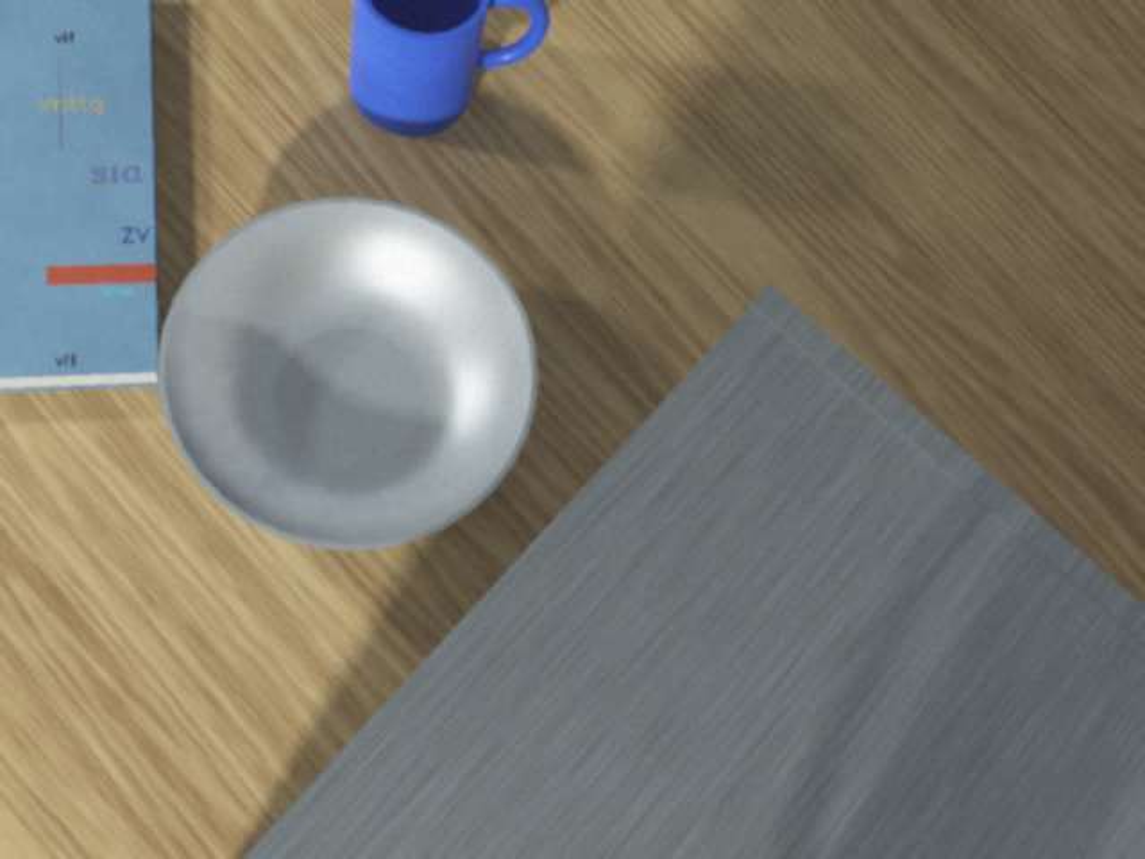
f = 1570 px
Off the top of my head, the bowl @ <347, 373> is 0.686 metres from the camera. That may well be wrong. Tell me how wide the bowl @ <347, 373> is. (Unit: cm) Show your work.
Depth ≈ 77.3 cm
Endpoints: (181, 290), (515, 457)
Span in pixels = √((515 − 181)² + (457 − 290)²) = 373 px
Actual span = depth × span in pixels / focal length = 77.3 × 373 / 1570 = 18.4 cm
